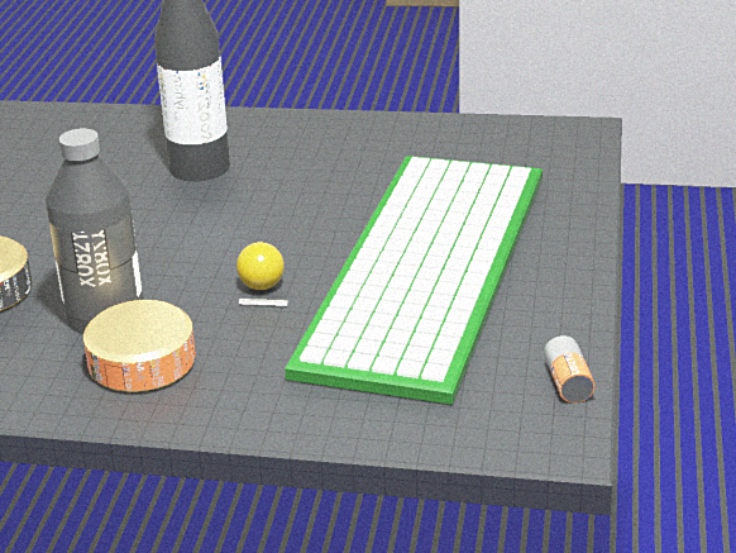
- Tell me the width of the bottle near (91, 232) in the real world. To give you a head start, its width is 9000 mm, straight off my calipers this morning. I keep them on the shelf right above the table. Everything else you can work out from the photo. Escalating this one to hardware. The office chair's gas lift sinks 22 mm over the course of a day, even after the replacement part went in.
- About 64 mm, going by the photo. Is 9000 mm a typo?
